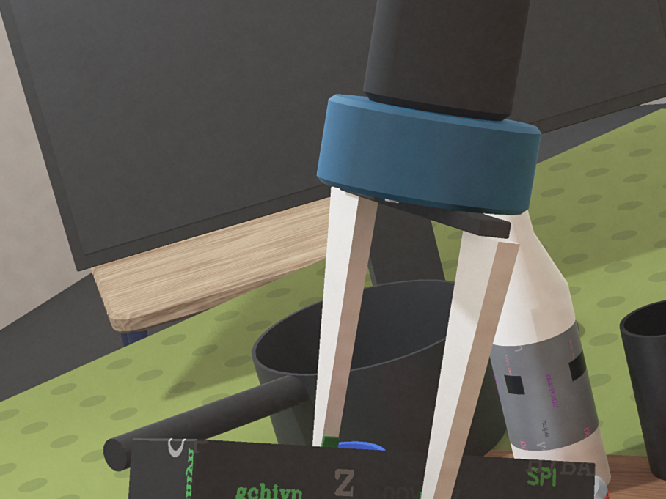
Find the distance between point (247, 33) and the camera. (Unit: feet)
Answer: 5.4 feet
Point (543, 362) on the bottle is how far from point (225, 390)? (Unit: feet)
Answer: 1.5 feet
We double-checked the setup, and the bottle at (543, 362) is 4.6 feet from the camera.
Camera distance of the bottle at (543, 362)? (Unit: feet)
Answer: 4.6 feet
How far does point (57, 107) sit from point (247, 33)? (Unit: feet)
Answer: 0.5 feet
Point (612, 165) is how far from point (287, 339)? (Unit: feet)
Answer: 2 feet
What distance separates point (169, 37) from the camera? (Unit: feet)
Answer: 5.4 feet
